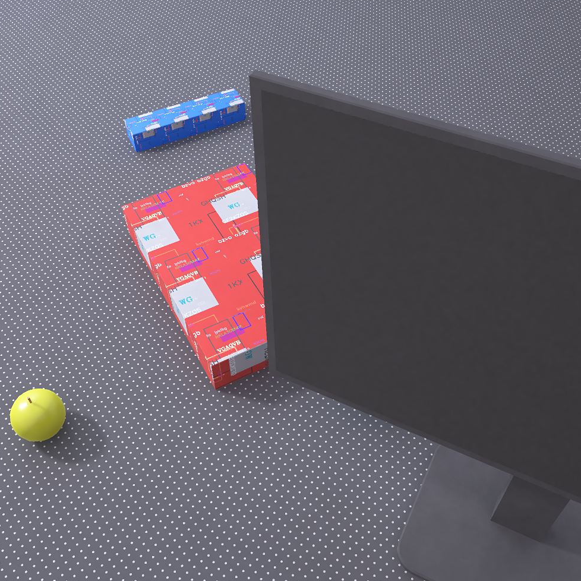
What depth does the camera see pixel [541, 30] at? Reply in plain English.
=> Around 144.4 cm.
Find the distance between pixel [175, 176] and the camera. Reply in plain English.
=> 116.7 cm, roughly.
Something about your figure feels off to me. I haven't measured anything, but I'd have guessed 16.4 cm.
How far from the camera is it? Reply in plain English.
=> Roughly 116.7 cm from the viewpoint.
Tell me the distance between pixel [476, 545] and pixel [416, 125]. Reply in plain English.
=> ~51.1 cm
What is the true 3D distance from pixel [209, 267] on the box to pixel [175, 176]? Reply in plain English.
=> approx 27.3 cm
